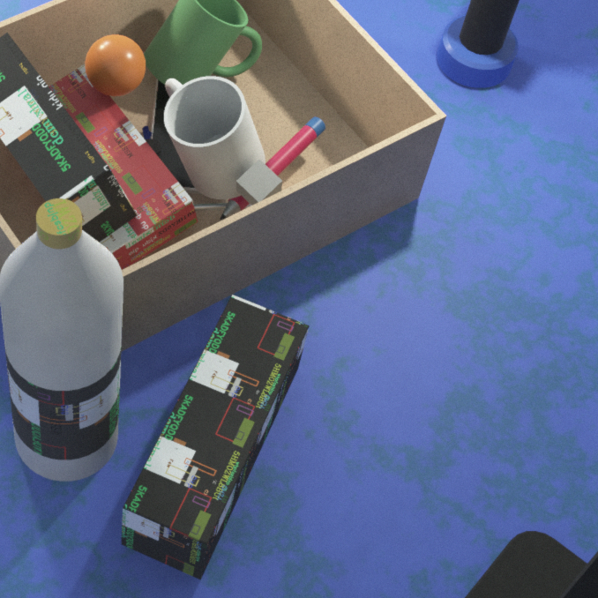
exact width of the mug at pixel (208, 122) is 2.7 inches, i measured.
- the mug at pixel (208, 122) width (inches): 2.7
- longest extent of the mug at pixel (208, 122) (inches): 4.4
